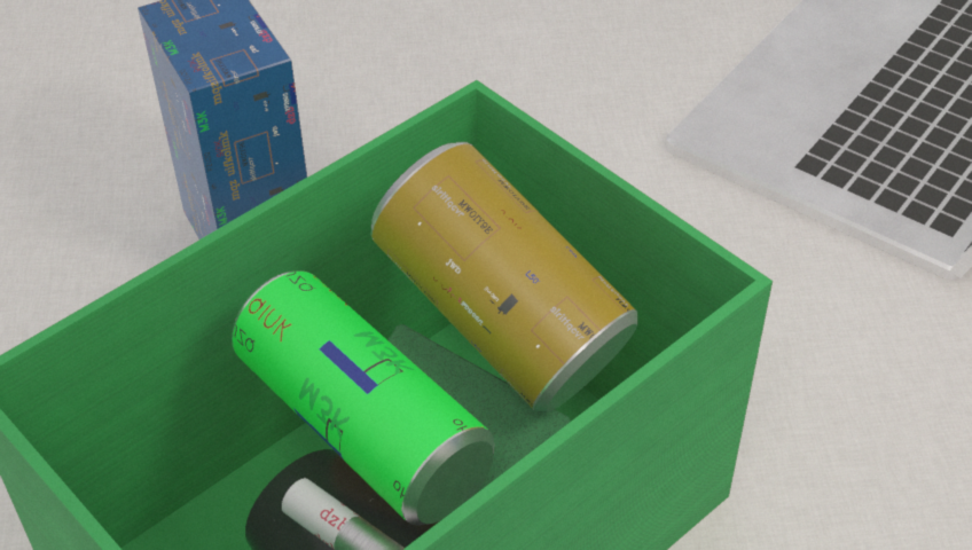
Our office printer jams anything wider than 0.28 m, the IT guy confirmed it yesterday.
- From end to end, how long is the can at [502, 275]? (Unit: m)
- 0.13 m
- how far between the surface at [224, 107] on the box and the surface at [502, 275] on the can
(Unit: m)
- 0.221 m
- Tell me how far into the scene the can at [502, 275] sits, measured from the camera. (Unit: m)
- 0.629 m
